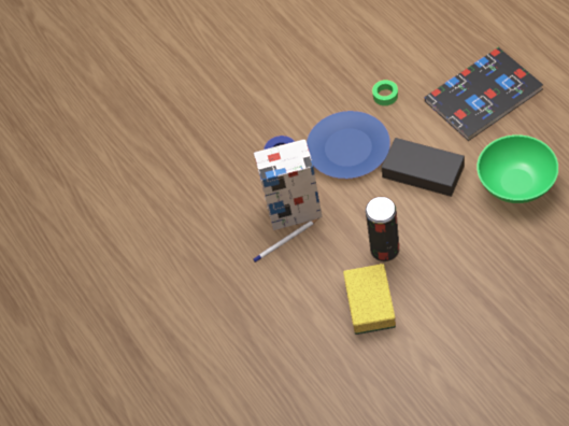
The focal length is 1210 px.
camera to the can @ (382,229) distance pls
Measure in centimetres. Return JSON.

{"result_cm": 206}

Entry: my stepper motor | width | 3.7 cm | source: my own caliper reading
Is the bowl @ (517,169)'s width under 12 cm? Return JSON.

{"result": false}

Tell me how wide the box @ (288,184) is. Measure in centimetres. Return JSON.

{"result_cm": 9}

